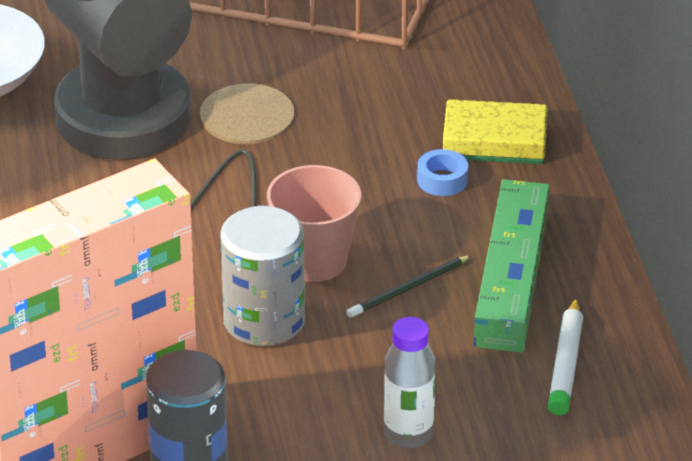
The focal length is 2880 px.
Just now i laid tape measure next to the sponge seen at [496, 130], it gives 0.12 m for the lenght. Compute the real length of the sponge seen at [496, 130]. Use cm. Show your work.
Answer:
Physical size ≈ 12.0 cm (your figure)
Answer: 12.0 cm
